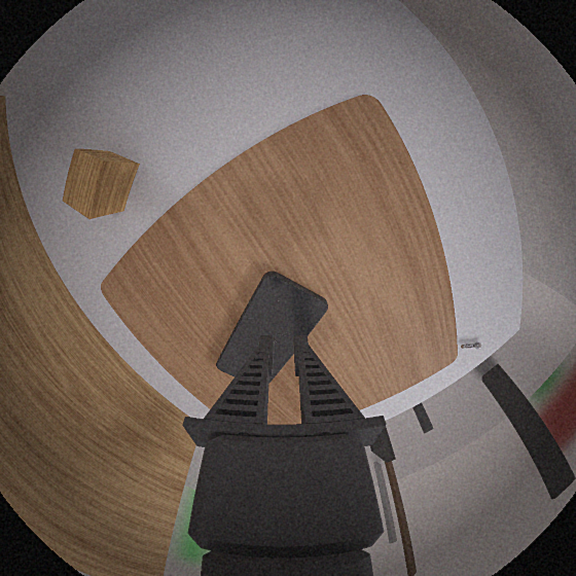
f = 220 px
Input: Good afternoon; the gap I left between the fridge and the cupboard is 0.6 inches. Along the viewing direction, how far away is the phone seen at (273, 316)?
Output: 8.2 inches
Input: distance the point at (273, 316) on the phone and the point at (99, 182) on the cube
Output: 8 inches
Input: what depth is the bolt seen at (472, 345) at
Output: 9.2 inches
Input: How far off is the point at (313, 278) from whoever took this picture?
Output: 7.9 inches
